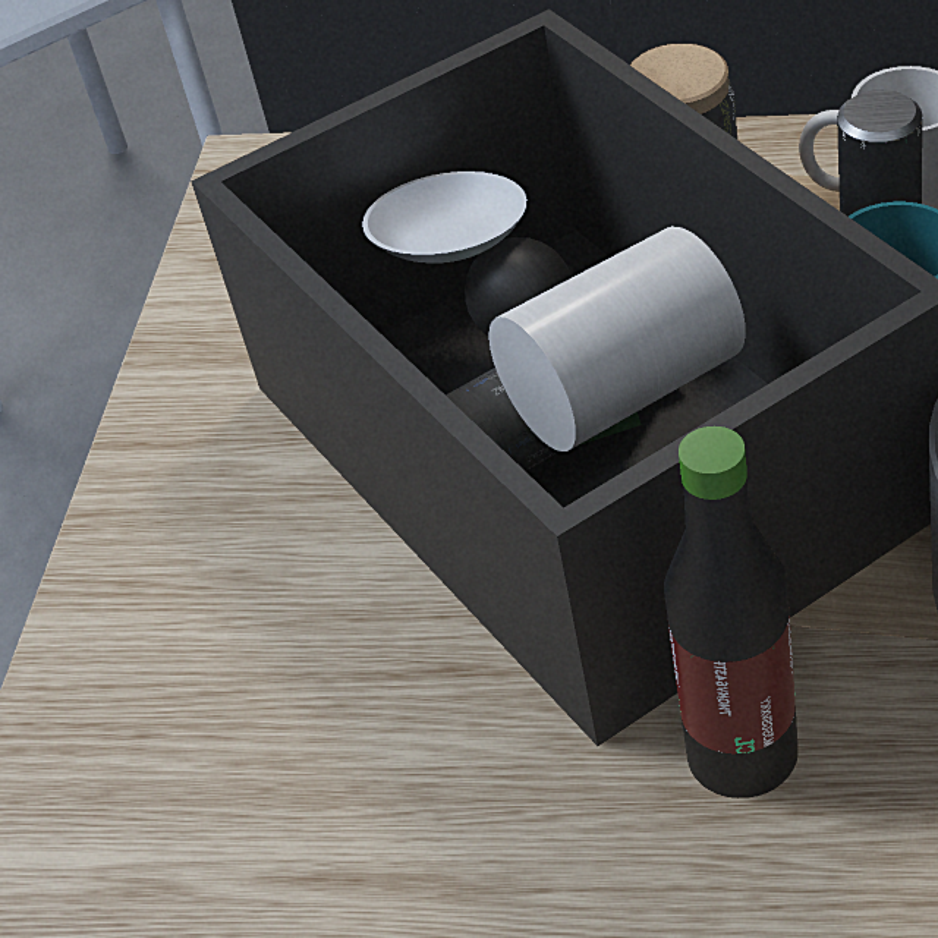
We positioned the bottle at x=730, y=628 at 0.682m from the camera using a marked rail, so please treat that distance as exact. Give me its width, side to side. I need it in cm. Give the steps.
Depth = 68.2 cm (your figure)
Opposite edges: (668, 618), (787, 606)
Apparent span = √((787 - 668)² + (618 - 606)²) = 120 px
Focal length ≈ 1930 px
Real span = depth · apparent span / focal length = 68.2 · 120 / 1930 = 4.2 cm
